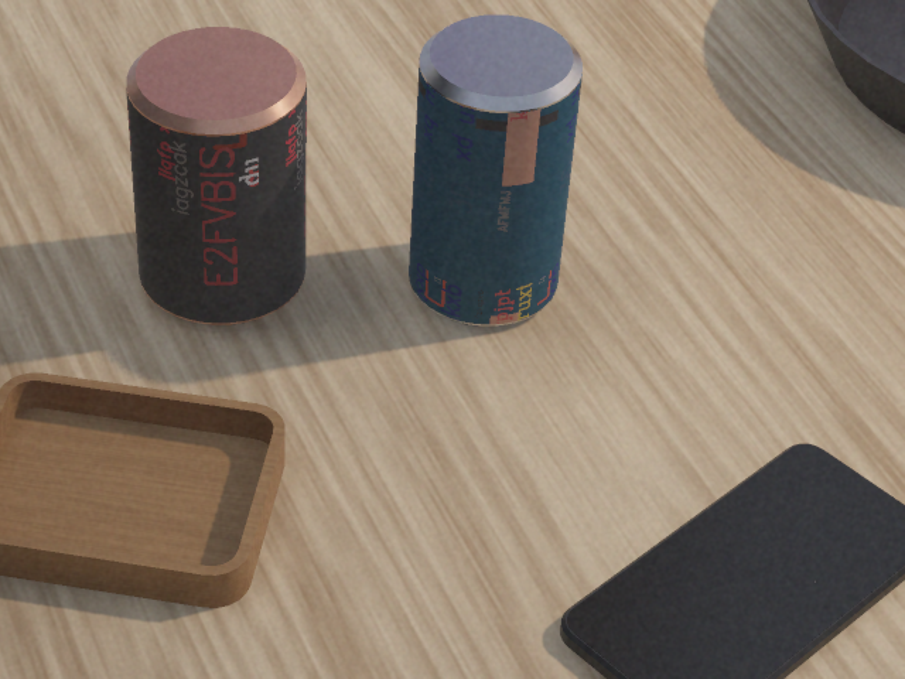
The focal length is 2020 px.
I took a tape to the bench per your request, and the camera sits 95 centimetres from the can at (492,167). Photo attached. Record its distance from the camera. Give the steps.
Depth ~ 95.0 cm (from the question)
Answer: 95.0 cm
